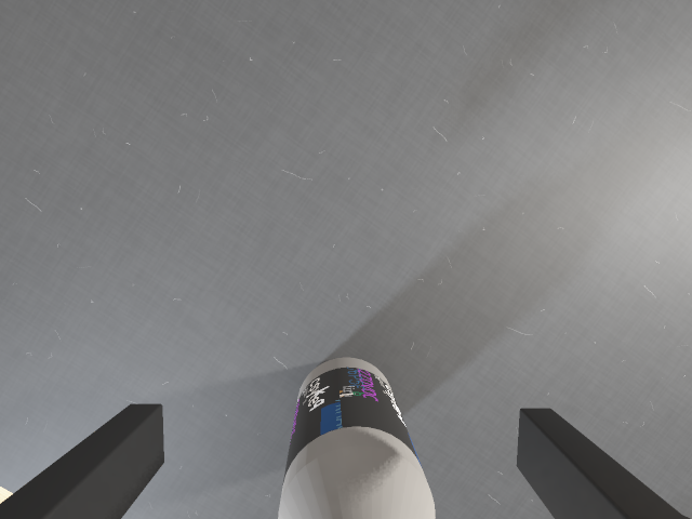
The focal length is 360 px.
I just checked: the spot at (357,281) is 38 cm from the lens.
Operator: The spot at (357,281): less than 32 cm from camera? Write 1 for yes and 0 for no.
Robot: 0
